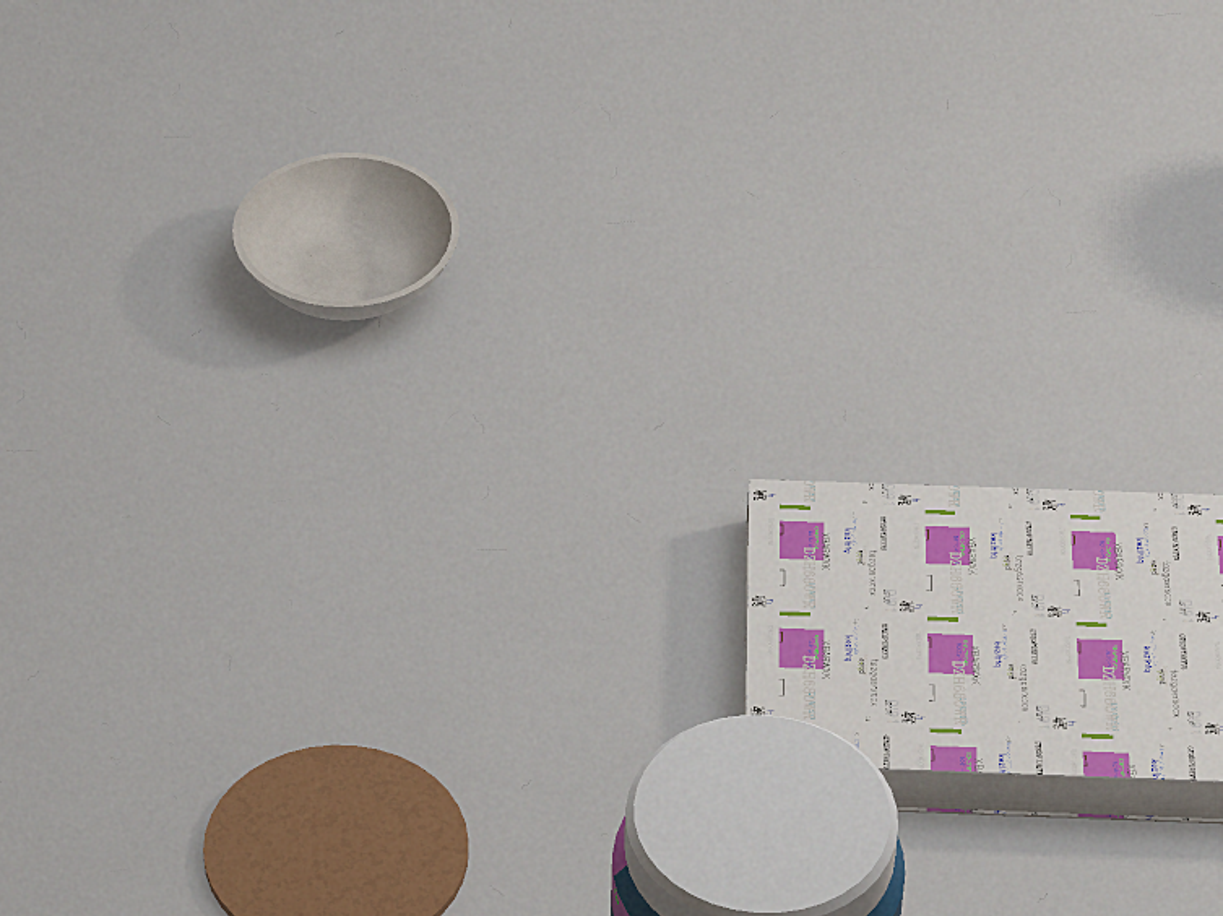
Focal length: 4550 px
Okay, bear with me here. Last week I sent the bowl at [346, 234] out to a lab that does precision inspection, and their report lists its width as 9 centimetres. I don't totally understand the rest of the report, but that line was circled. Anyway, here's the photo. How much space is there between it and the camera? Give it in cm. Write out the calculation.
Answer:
True size = 9.0 cm (your figure)
Edges: (234, 236), (457, 236)
Size in the image = 457 - 234 = 223 px
Distance from the camera = focal length * true size / size in the image = 4550 * 9.0 / 223 = 183.6 cm
